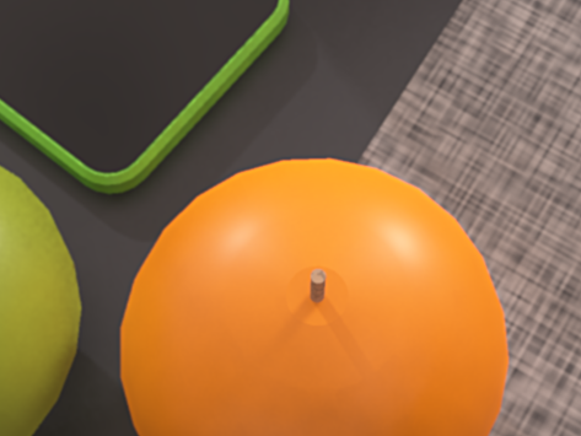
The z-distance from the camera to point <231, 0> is 320 mm.
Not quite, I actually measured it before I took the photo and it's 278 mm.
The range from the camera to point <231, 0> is 278 mm.
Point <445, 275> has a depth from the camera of 206 mm.
